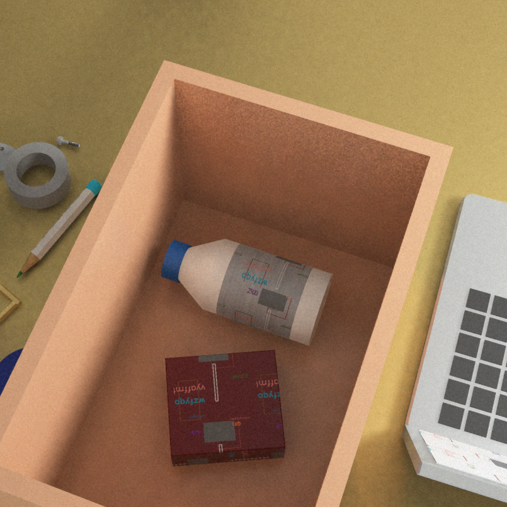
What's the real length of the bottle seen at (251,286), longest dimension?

About 12.4 centimeters

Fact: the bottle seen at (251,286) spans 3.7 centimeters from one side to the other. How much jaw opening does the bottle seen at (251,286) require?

3.7 centimeters

